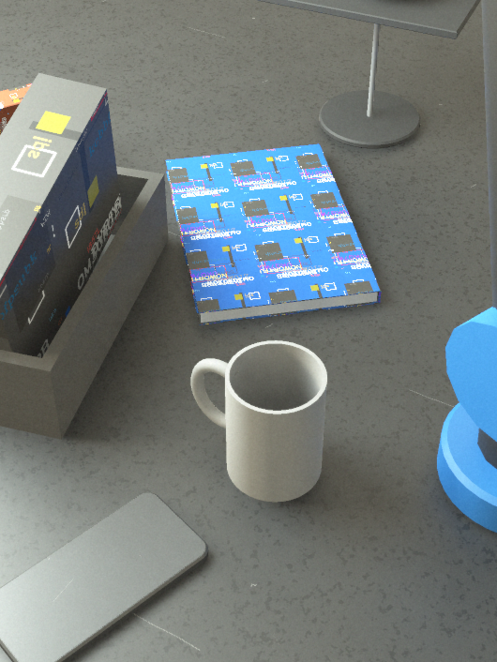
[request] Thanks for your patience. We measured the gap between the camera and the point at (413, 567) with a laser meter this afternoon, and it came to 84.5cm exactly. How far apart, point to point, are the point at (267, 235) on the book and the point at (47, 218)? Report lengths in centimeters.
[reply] 29.3
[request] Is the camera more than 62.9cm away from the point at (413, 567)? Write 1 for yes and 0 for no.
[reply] 1
